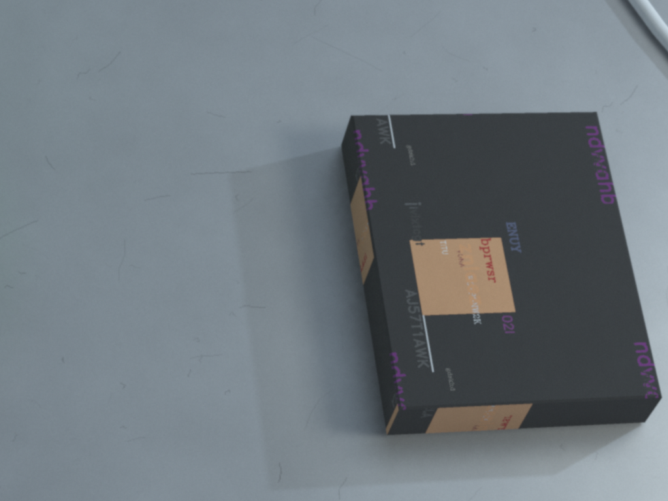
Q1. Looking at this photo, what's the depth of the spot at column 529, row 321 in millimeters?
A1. 750

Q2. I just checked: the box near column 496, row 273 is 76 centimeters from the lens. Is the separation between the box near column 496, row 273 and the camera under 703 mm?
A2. no

